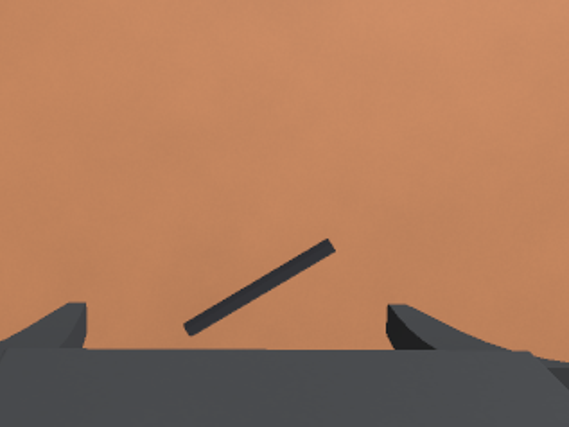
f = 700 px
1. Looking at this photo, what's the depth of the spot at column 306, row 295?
18.5 cm
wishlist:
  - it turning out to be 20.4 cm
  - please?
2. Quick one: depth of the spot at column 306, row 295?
18.5 cm
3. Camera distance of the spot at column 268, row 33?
16.9 cm
